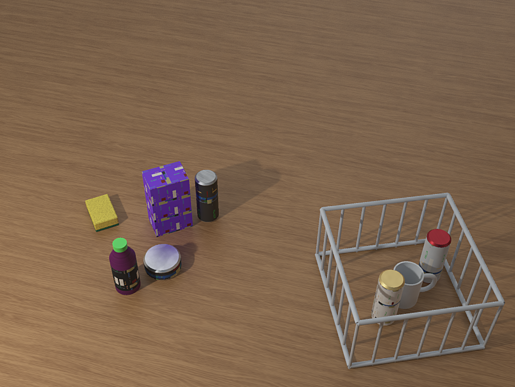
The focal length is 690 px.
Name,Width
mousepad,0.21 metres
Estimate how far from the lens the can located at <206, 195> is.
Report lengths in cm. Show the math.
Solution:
Real size: about 5.1 cm
Edge pixels: (196, 196), (218, 195)
Apparent size = sqrt((218 - 196)^2 + (196 - 195)^2) = 22 px
Depth = focal length * real size / apparent size = 690 * 5.1 / 22 = 160.0 cm
